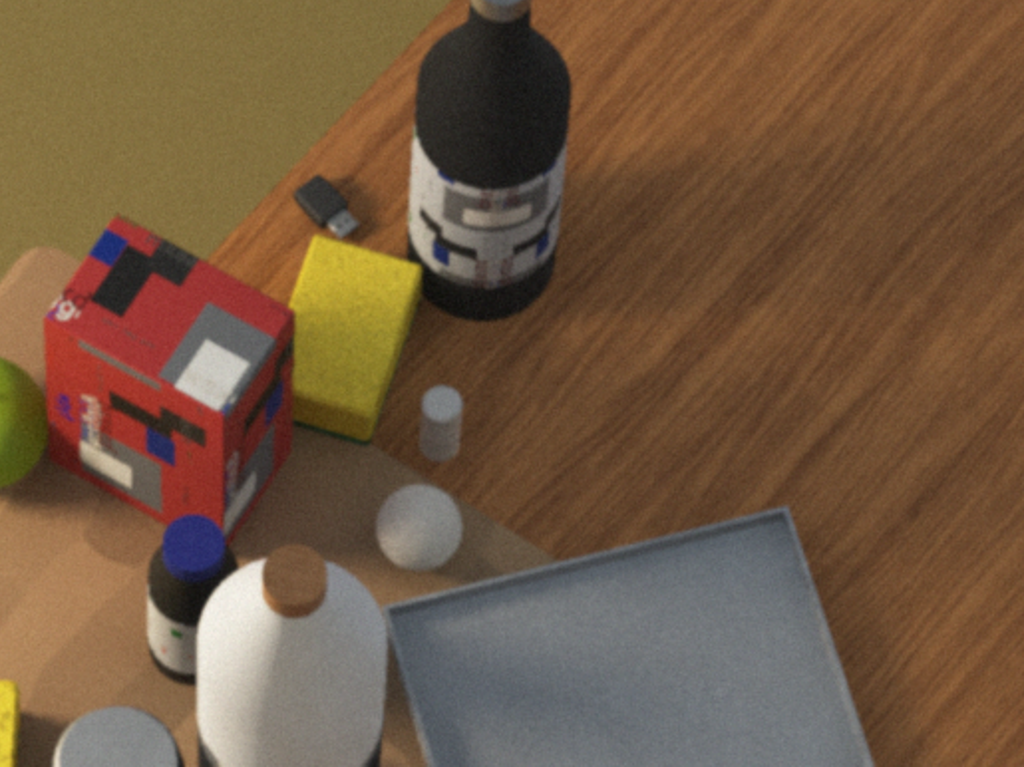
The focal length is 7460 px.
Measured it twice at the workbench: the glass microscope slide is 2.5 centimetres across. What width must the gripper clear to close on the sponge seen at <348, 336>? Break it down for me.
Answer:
Distance from the camera ~ 374.5 cm
Edges: (295, 326), (398, 357)
Size in pixels = sqrt((398 - 295)**2 + (357 - 326)**2) = 108 px
True size = distance from the camera * size in pixels / focal length = 374.5 * 108 / 7460 = 5.4 cm
